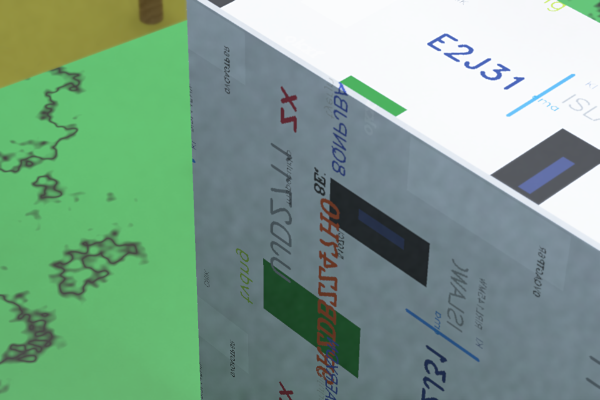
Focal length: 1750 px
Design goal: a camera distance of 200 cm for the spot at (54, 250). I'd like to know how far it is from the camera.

63.6 cm

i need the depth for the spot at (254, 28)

36.3 cm

